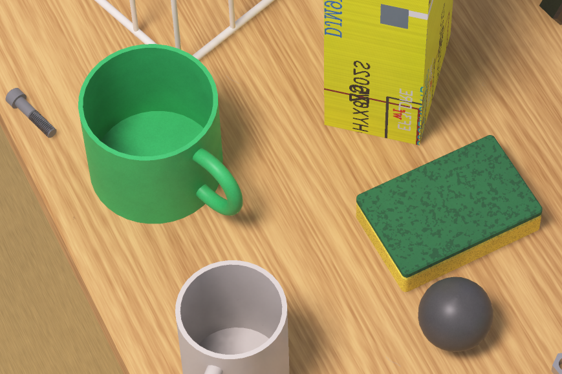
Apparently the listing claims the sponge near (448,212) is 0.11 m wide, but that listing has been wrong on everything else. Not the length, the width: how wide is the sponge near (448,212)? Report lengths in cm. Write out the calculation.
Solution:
Distance ≈ 144.1 cm
Edges: (425, 163), (472, 261)
Size in the image = √((472 - 425)² + (261 - 163)²) = 109 px
Focal length ≈ 2230 px
Real size = distance · size in the image / focal length = 144.1 · 109 / 2230 = 7.0 cm
